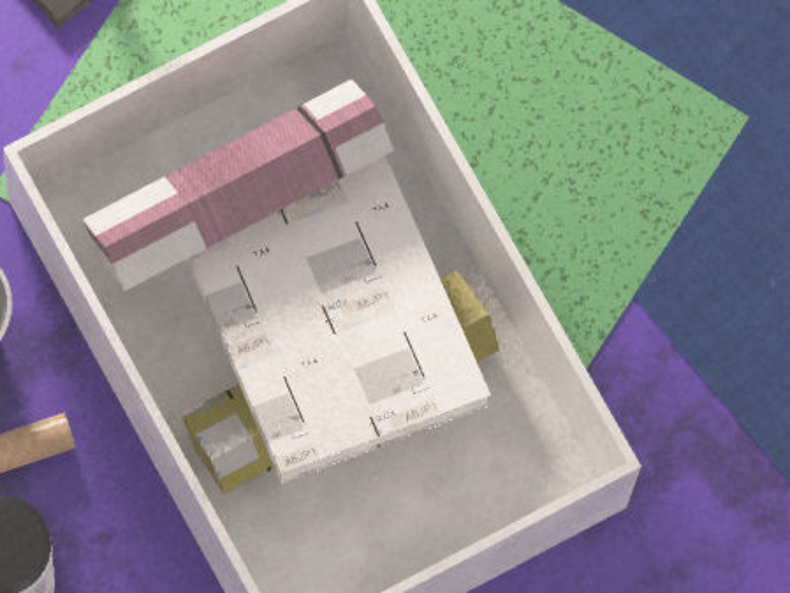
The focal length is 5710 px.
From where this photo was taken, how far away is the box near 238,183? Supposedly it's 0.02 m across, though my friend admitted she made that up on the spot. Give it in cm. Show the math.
Real span ≈ 5.4 cm
Edges: (221, 149), (258, 220)
Span in the image = sqrt((258 - 221)^2 + (220 - 149)^2) = 80 px
Distance from the camera = focal length * real span / span in the image = 5710 * 5.4 / 80 = 385.4 cm
